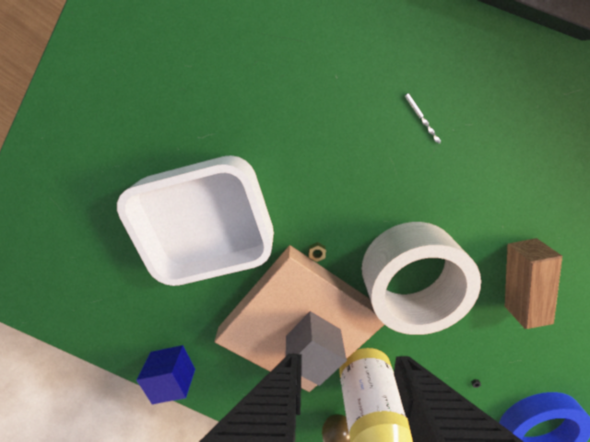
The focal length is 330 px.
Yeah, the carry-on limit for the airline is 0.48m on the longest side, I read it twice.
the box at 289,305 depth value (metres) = 0.337
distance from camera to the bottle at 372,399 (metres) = 0.334
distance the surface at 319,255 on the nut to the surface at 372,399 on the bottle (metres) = 0.155
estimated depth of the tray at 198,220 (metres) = 0.321
